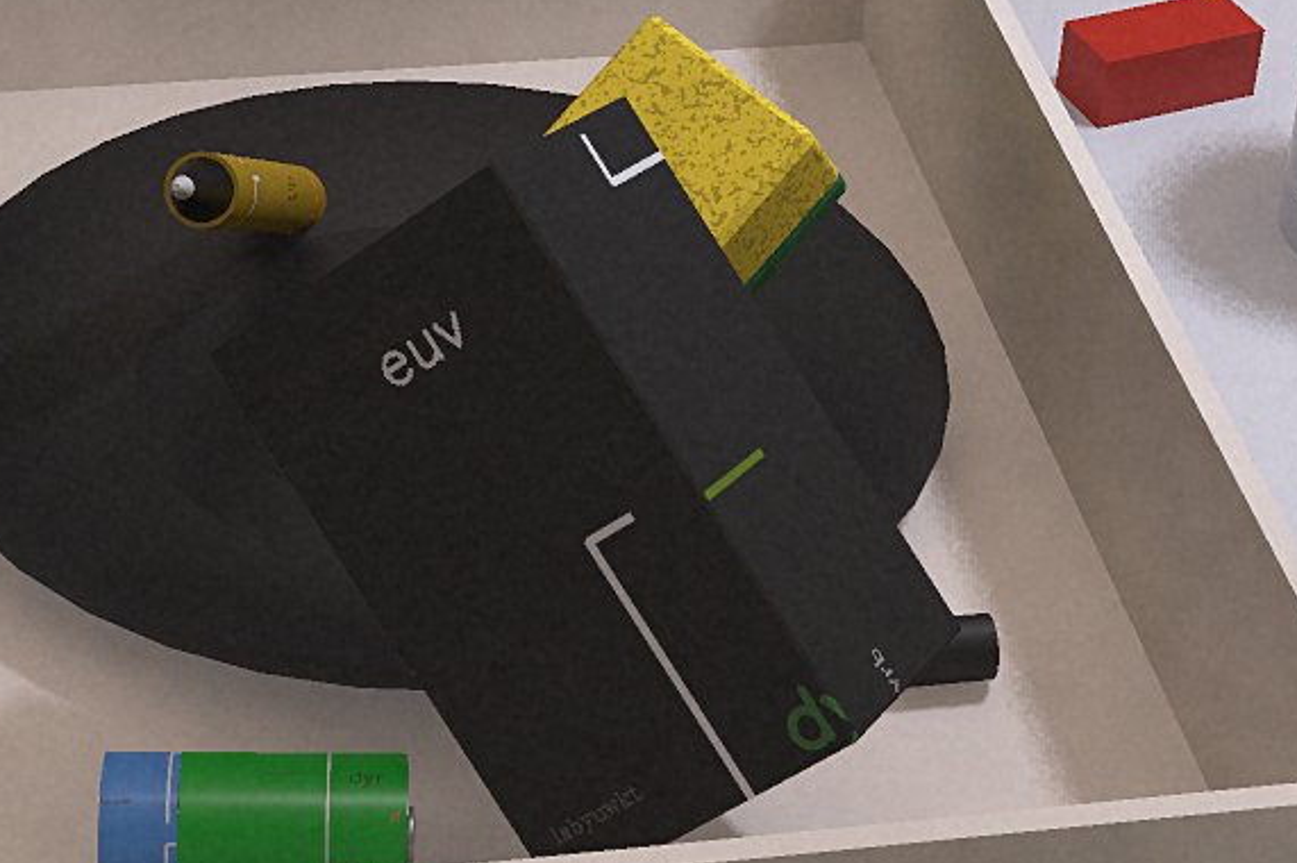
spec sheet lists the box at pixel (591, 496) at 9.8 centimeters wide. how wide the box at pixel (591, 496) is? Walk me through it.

Real size = 9.8 cm (given)
There's nothing to calculate: the width is 9.8 cm.
